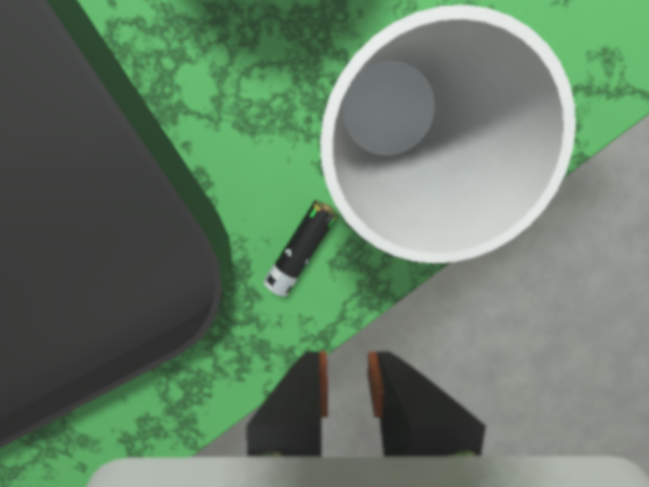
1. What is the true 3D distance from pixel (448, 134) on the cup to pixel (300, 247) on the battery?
~8.6 cm
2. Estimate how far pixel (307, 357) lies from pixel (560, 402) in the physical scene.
~127.8 cm
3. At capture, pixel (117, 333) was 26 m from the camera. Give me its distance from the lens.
That 26 m doesn't fit this picture. I'd estimate 26.4 cm.
